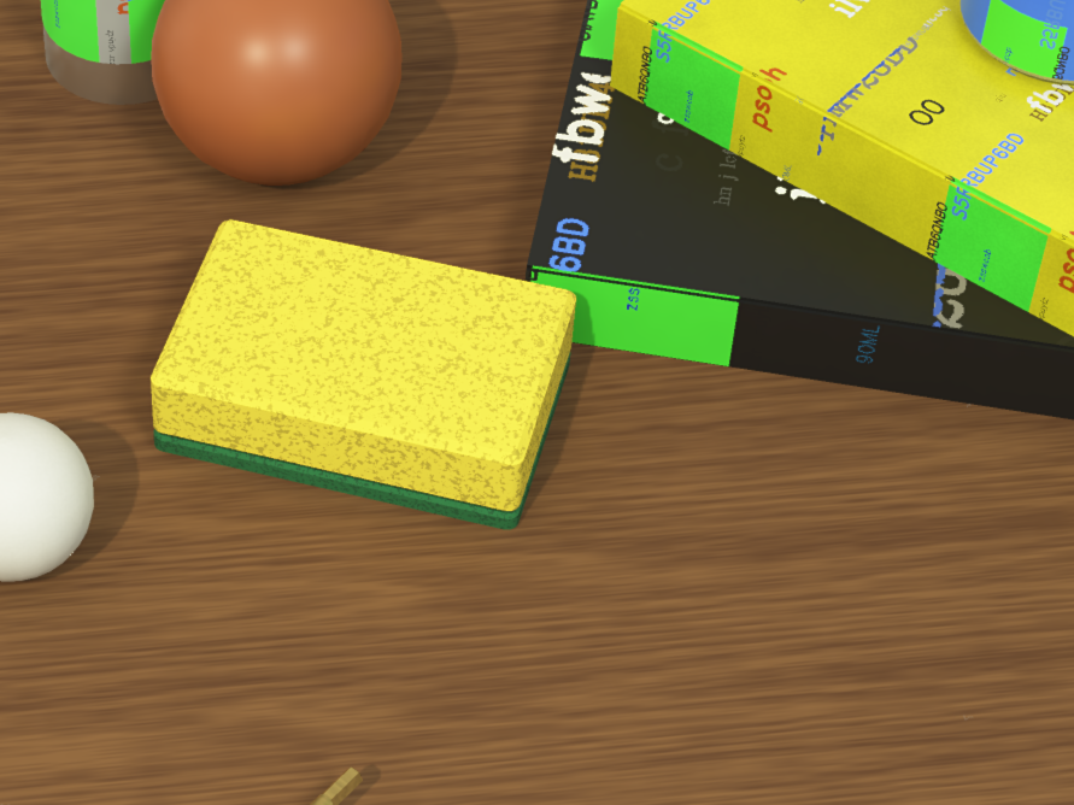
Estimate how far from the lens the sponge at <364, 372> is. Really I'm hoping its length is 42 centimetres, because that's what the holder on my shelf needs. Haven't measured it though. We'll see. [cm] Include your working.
Actual span ~ 9.5 cm
Endpoints: (173, 327), (554, 414)
Span in pixels = sqrt((554 - 173)**2 + (414 - 327)**2) = 391 px
Focal length ~ 2940 px
Depth = focal length * actual span / span in pixels = 2940 * 9.5 / 391 = 71.4 cm
